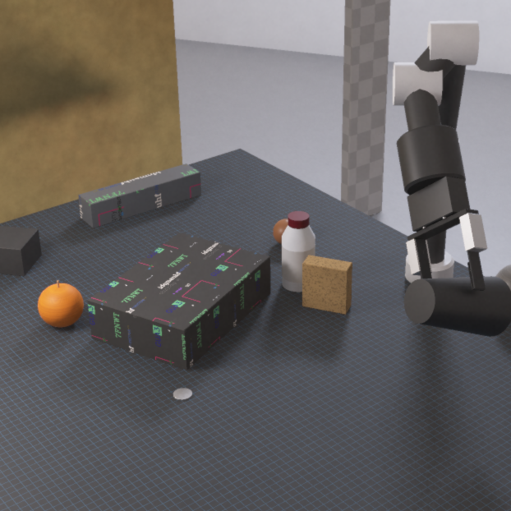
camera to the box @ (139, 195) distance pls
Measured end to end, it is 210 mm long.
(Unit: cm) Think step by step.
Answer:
Actual size = 21.0 cm, as given
Edges: (80, 212), (200, 178)
Size in pixels = √((200 − 80)² + (212 − 178)²) = 125 px
Focal length ≈ 1070 px
Distance from the camera = focal length × actual size ÷ size in pixels = 1070 × 21.0 ÷ 125 = 179.8 cm
